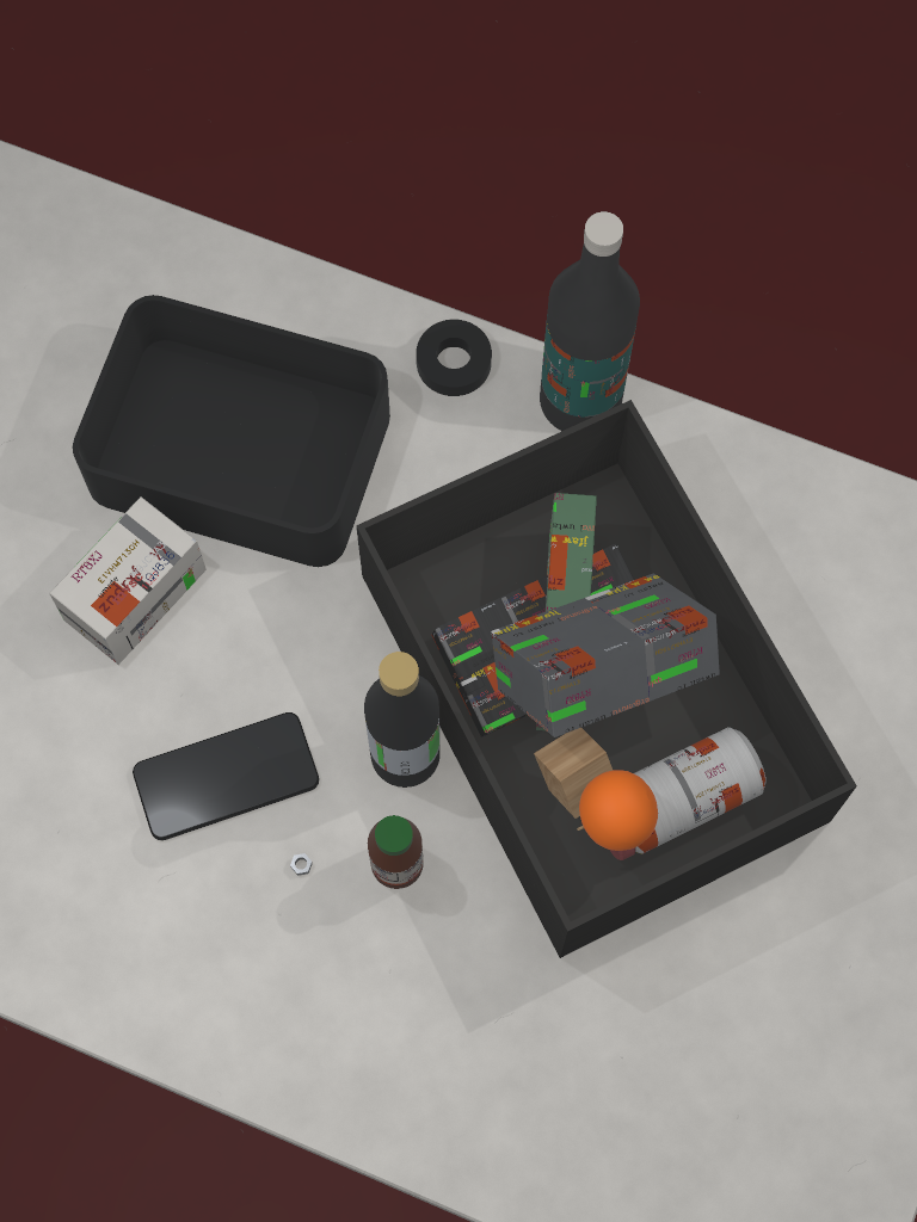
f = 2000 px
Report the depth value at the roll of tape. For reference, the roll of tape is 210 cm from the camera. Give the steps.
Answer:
Depth ≈ 210.0 cm (from the question)
So the depth is 210.0 cm.
